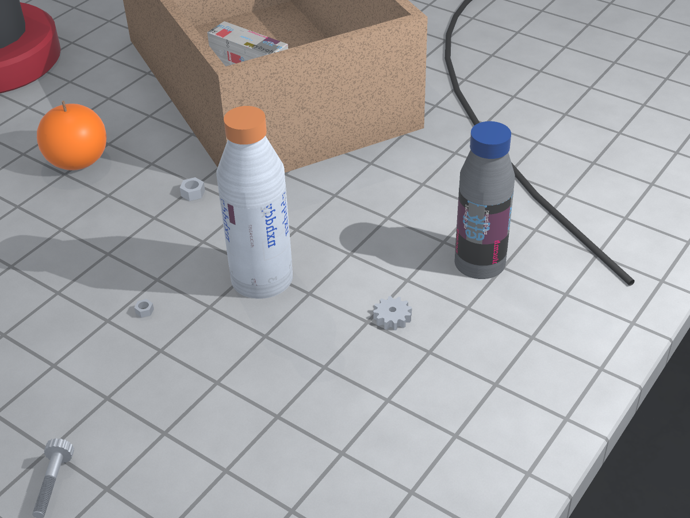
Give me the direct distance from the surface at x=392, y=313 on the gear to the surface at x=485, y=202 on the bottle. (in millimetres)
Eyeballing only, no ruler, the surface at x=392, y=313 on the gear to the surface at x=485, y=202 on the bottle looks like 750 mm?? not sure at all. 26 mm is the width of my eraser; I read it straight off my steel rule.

From the surface at x=392, y=313 on the gear to the surface at x=485, y=202 on the bottle it is 111 mm.

